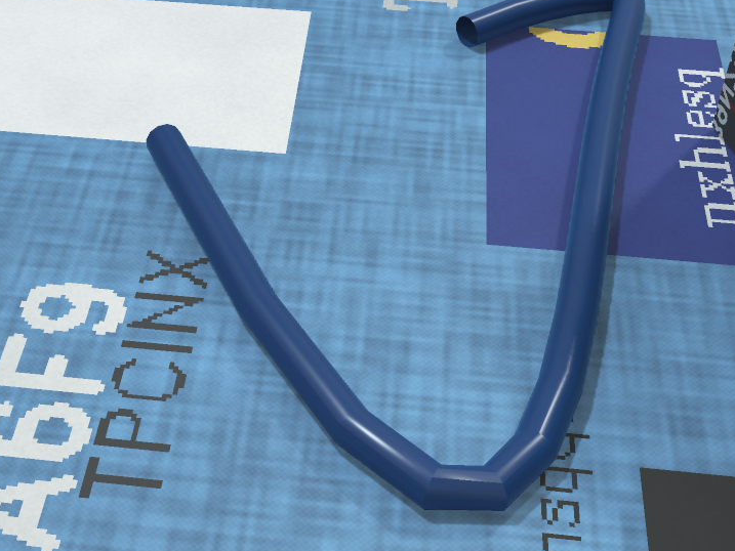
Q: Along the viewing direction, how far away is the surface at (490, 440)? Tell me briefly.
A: The camera sees the surface at (490, 440) at a depth of 18.8 cm.
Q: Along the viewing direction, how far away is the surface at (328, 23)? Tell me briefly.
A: The surface at (328, 23) is at a depth of 26.5 cm.
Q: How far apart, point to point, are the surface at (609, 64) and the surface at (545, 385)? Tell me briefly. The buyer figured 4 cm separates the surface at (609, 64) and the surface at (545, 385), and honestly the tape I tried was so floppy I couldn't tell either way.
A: The distance from the surface at (609, 64) to the surface at (545, 385) is 8.2 cm.
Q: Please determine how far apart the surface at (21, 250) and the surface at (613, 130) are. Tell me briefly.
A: The distance from the surface at (21, 250) to the surface at (613, 130) is 10.1 cm.
